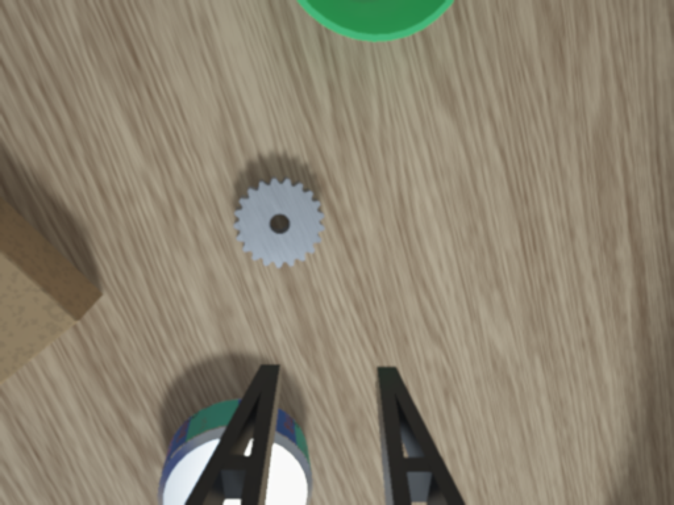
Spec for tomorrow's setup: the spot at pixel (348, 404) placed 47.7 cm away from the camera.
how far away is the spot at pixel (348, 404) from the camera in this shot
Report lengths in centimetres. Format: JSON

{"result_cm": 30.2}

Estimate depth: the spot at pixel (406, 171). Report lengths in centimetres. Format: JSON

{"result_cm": 27.1}

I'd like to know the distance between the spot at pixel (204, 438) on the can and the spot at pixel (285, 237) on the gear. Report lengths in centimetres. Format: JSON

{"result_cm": 11.5}

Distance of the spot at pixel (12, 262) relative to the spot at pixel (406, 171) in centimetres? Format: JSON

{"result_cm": 19.7}

